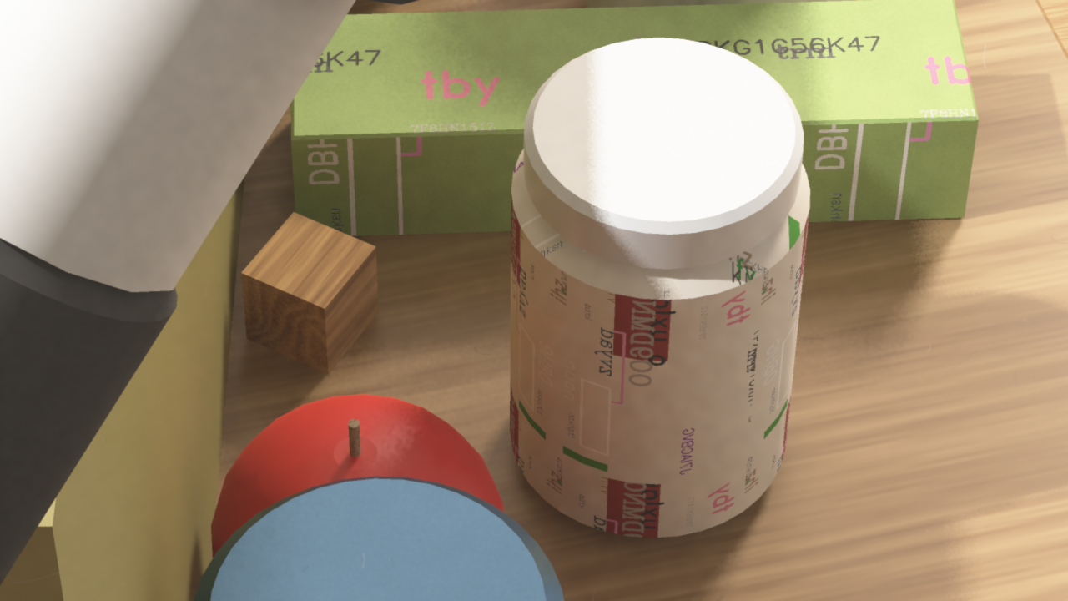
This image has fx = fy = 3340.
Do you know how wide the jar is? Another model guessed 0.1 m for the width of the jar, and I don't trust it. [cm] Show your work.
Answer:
Depth ≈ 76.7 cm
Endpoints: (510, 284), (801, 290)
Size in pixels = √((801 − 510)² + (290 − 284)²) = 291 px
True size = depth × size in pixels ÷ focal length = 76.7 × 291 ÷ 3340 = 6.7 cm
